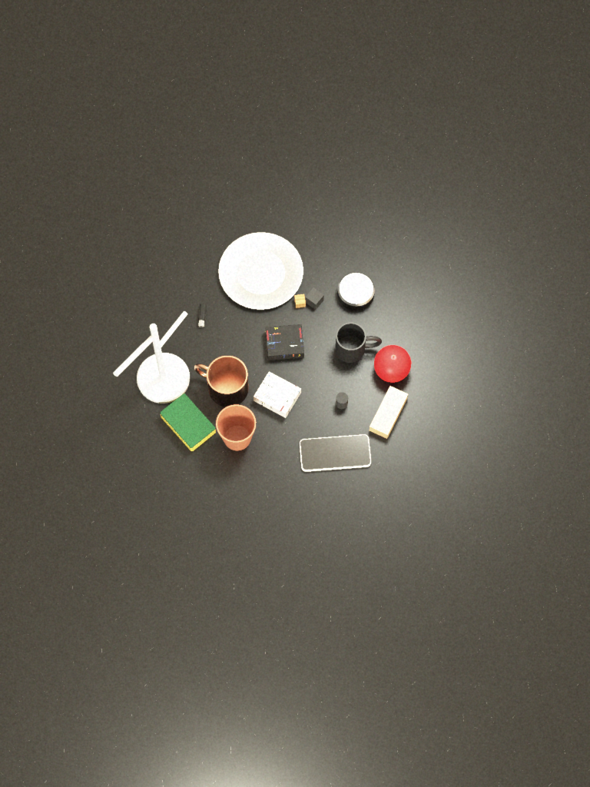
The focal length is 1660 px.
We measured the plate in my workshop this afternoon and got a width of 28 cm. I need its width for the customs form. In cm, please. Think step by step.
True span ~ 28.0 cm (given)
There's nothing to calculate: the width is 28.0 cm.
